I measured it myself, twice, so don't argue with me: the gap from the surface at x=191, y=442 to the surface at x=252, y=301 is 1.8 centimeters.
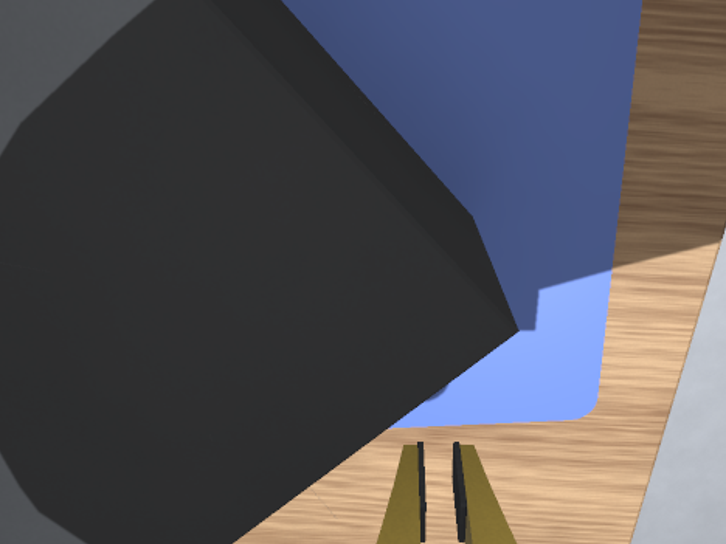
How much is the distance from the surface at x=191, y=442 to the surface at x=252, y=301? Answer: 1.8 centimeters
